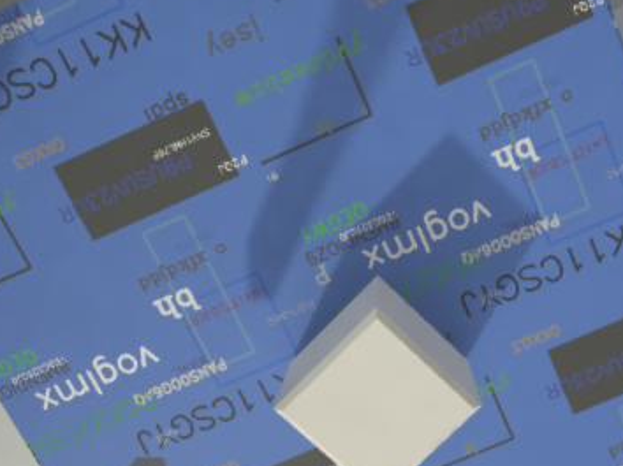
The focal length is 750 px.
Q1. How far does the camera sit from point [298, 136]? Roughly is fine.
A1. 16 cm

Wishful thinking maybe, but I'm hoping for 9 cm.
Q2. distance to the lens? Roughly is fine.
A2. 16 cm

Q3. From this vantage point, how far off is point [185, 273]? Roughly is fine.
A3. 17 cm

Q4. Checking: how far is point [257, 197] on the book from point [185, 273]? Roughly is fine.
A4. 2 cm

